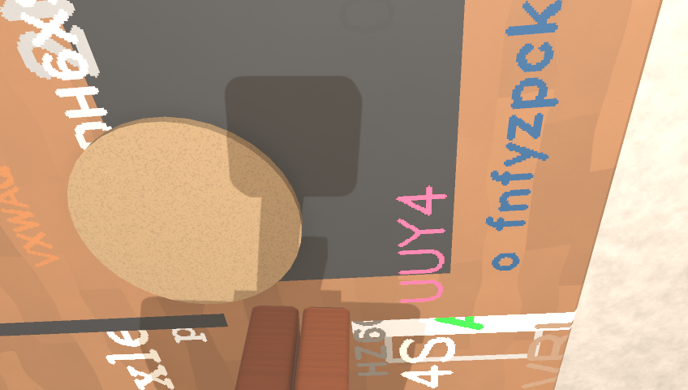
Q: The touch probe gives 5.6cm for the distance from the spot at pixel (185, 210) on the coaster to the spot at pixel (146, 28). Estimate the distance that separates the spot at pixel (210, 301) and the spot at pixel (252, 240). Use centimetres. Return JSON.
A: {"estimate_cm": 3.5}
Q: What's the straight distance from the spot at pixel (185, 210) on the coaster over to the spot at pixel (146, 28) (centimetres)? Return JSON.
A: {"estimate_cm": 5.6}
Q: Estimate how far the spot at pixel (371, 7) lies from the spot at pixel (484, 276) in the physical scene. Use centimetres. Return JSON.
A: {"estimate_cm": 10.1}
